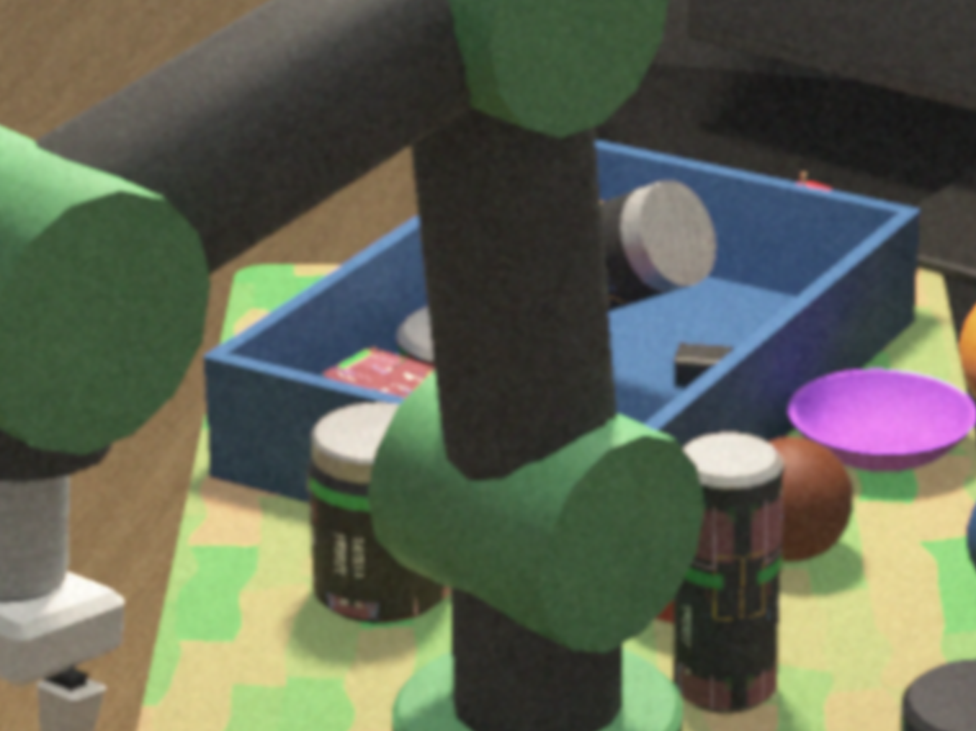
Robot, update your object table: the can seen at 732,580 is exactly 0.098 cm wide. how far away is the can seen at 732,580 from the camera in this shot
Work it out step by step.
0.098 cm can't be right, so I'll go by the picture.
Real size ≈ 4.5 cm
Opposite edges: (689, 573), (779, 575)
Apparent size = √((779 − 689)² + (575 − 573)²) = 90 px
Focal length ≈ 3630 px
Depth = focal length × real size ÷ apparent size = 3630 × 4.5 ÷ 90 = 181.5 cm
